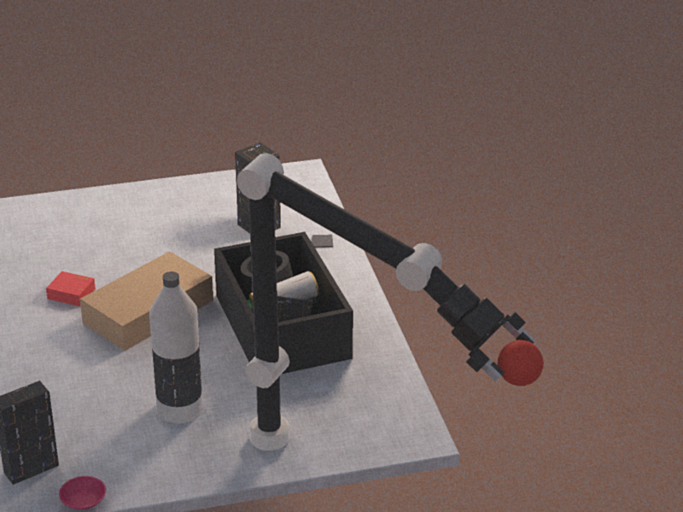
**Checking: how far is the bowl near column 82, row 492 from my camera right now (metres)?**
2.8

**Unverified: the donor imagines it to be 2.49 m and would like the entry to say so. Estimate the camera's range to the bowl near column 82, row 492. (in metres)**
2.8

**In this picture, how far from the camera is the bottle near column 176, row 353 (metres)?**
2.87

